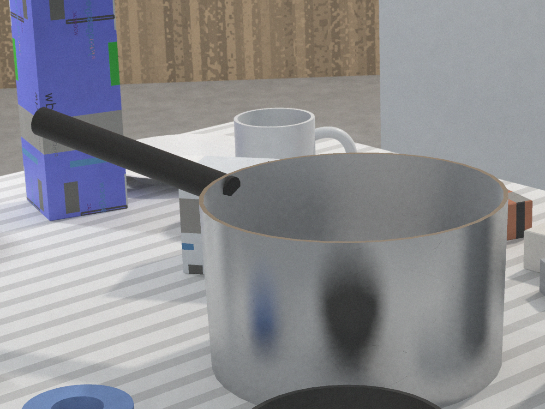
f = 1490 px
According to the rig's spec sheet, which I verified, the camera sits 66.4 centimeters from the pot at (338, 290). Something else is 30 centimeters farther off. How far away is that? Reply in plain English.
Going by the figure you gave, it's 96.4 centimeters.
